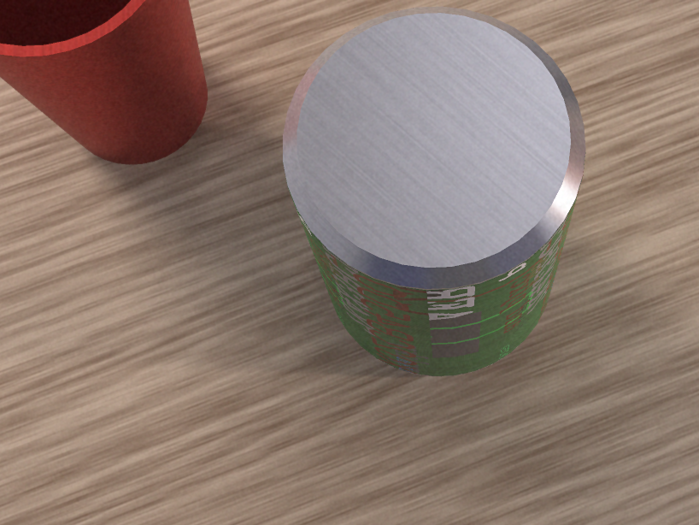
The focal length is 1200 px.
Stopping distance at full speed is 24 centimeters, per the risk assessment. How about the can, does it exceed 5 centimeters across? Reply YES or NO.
YES.
